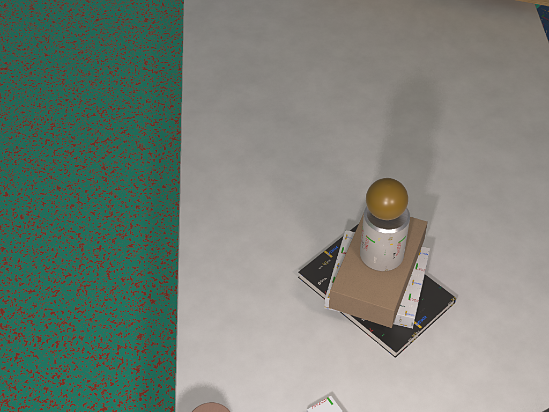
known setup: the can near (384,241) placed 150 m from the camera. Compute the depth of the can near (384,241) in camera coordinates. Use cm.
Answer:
Roughly 149 cm. The 150 m figure must have the wrong number or unit.
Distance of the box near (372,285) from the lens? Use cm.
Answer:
154 cm
